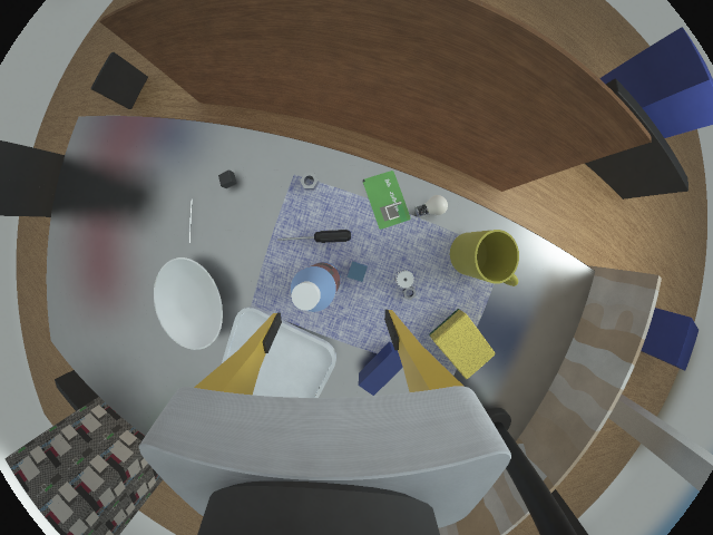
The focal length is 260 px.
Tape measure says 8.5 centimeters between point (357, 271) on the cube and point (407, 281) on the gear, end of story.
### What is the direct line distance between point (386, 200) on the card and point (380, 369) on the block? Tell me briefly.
Point (386, 200) on the card and point (380, 369) on the block are 29.1 centimeters apart.

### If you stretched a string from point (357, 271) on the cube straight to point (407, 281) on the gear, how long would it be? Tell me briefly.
Between point (357, 271) on the cube and point (407, 281) on the gear, the distance is 8.5 centimeters.

